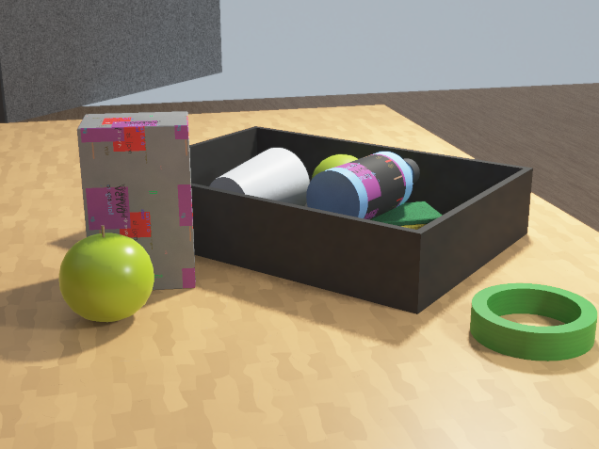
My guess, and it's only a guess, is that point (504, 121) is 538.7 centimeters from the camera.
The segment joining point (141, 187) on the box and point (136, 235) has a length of 4.6 centimeters.
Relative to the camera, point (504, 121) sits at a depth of 469.5 centimeters.
